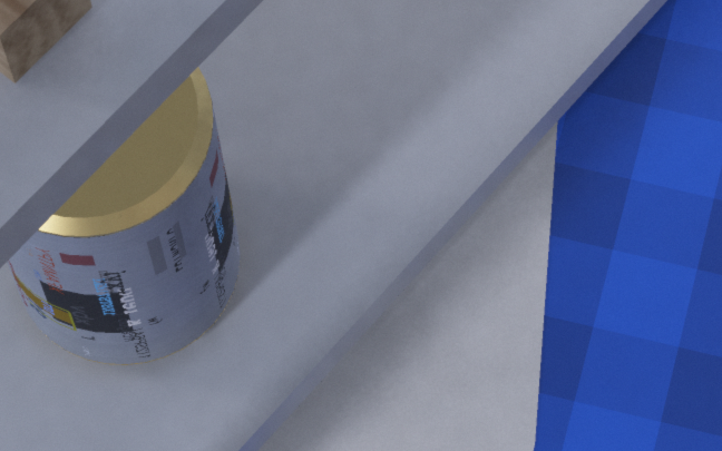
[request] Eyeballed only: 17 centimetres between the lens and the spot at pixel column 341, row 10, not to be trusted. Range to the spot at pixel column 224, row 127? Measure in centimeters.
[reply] Approximately 91.9 centimetres.
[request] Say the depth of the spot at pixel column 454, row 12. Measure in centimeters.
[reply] It's about 93.4 centimetres away.
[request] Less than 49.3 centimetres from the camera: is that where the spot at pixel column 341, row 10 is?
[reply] no
